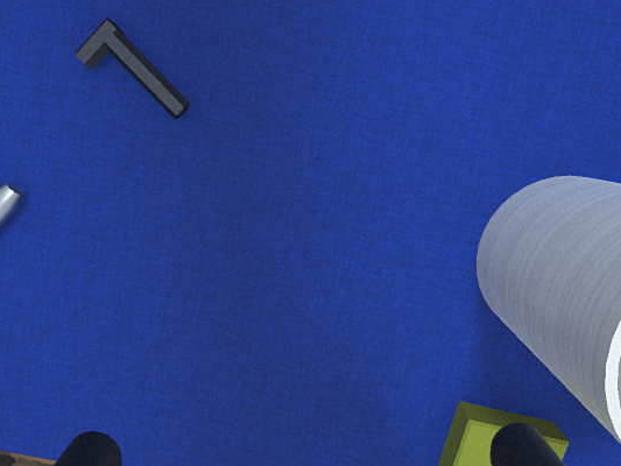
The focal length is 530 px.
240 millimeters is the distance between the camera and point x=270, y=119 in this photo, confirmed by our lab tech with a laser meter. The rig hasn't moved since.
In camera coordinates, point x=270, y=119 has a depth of 240 millimeters.
